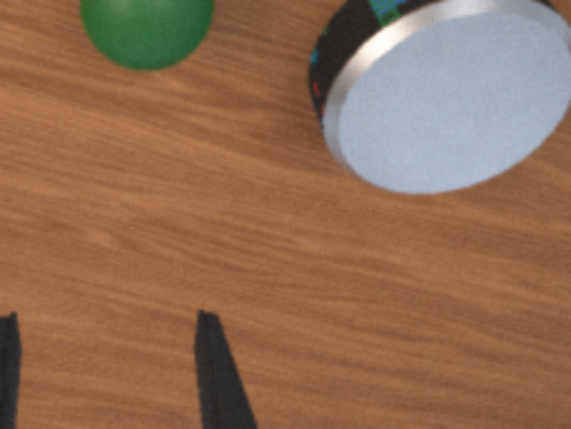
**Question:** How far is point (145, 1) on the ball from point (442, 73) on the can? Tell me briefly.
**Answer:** Estimated: 10.2 cm.

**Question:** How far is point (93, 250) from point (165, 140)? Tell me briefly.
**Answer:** Roughly 7.2 cm in a straight line.

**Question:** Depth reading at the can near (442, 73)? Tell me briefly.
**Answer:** Around 26.4 cm.

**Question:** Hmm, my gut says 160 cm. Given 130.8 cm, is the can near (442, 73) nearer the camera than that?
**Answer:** yes

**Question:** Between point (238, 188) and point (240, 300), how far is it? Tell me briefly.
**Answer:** About 7.8 cm apart.

